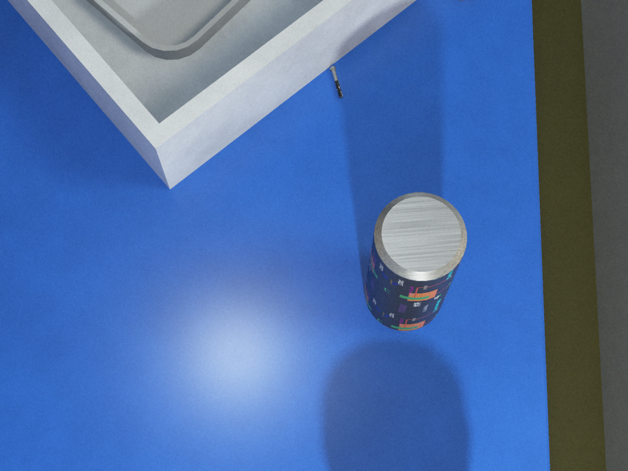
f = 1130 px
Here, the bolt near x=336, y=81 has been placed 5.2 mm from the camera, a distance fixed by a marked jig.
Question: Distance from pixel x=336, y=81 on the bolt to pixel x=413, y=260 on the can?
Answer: 220 mm

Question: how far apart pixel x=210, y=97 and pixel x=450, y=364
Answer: 237 mm

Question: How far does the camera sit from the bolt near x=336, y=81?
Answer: I think there's been a mix-up: it looks like 813 mm, not 5.2 mm.

